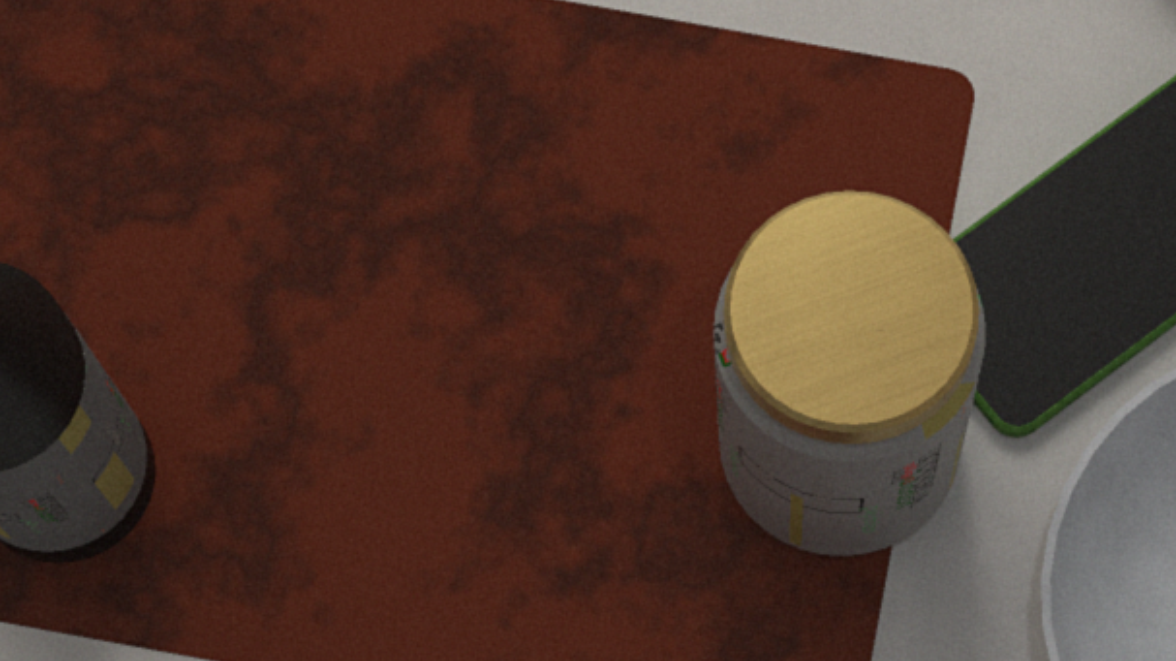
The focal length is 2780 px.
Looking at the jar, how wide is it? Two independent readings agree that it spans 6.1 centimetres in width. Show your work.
Physical size ≈ 6.1 cm (your figure)
No estimate is needed, so the answer is 6.1 cm.
